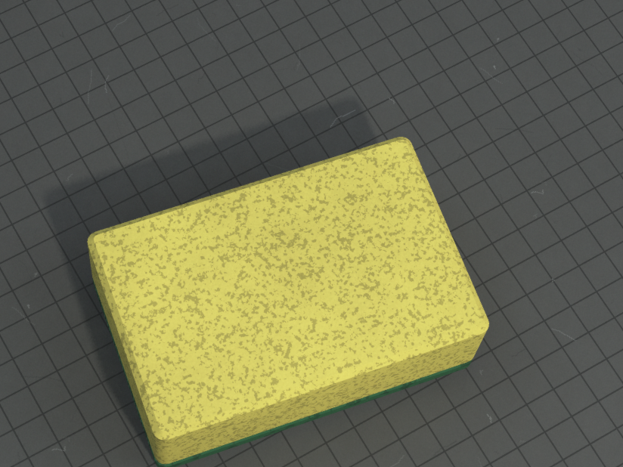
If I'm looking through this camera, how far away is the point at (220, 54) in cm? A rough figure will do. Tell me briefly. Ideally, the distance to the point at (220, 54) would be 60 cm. 58 cm.
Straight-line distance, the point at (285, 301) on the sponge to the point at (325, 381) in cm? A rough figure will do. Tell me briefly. Around 3 cm.
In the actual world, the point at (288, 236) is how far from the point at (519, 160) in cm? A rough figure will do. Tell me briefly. roughly 10 cm
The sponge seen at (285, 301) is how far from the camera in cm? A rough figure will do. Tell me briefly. The sponge seen at (285, 301) sits about 51 cm away.
